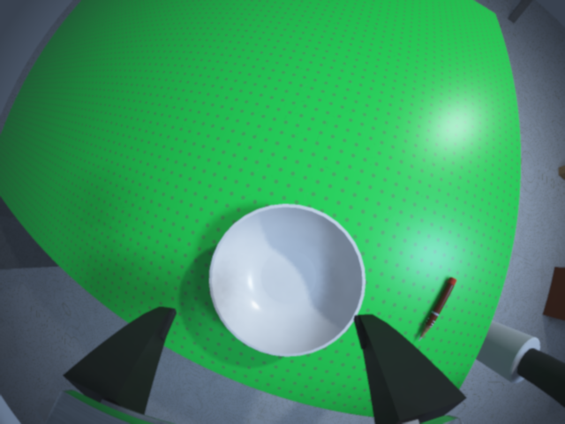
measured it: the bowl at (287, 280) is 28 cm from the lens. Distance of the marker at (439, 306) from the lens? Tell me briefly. That's 25.2 cm.
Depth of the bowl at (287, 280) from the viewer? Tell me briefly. Using the given value, 28 cm.
